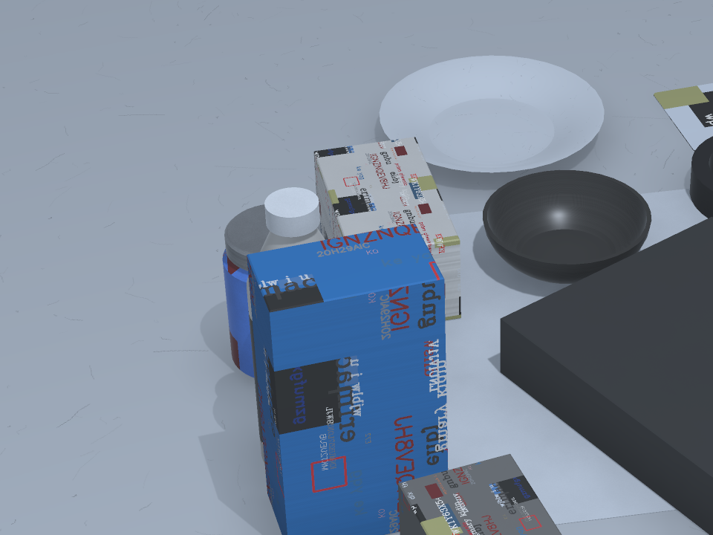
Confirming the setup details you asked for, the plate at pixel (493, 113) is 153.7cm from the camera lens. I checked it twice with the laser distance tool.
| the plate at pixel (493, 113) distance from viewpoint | 153.7cm. |
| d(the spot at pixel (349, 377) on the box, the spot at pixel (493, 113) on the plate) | 47.9cm. |
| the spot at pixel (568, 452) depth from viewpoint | 122.7cm. |
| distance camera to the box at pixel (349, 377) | 110.3cm. |
